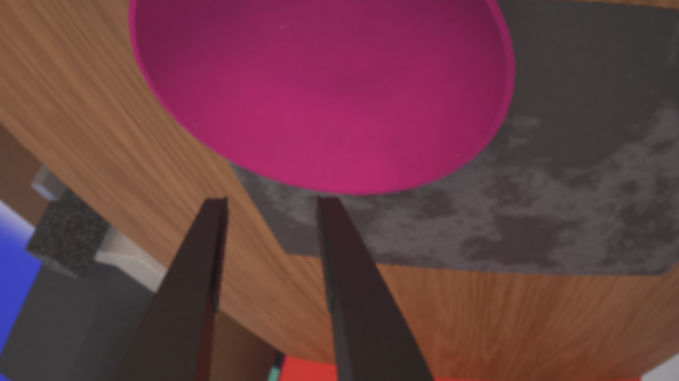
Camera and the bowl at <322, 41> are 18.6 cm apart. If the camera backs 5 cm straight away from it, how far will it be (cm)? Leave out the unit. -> 23.6
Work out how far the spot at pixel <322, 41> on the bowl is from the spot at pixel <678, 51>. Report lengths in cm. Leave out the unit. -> 16.8
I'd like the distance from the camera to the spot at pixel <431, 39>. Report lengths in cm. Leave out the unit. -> 17.2
